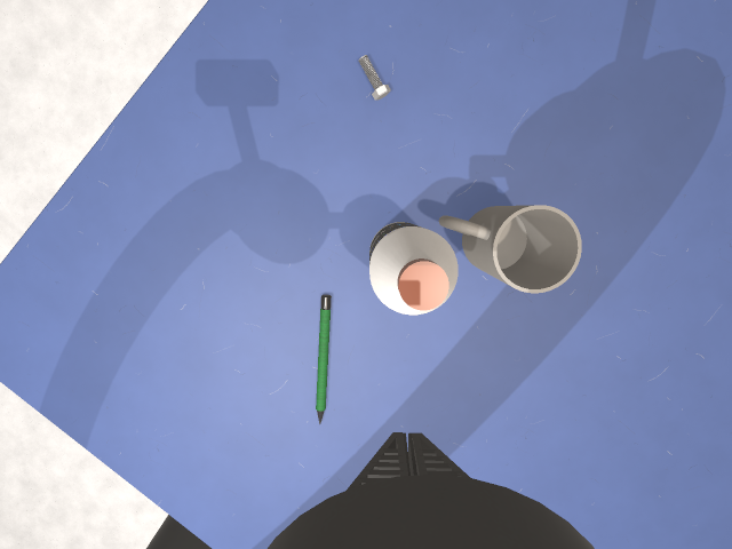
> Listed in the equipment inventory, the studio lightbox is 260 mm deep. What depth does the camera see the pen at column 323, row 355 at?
about 444 mm
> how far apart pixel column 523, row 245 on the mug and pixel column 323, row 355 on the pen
about 237 mm
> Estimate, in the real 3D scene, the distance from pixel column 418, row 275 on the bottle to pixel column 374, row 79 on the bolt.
about 241 mm
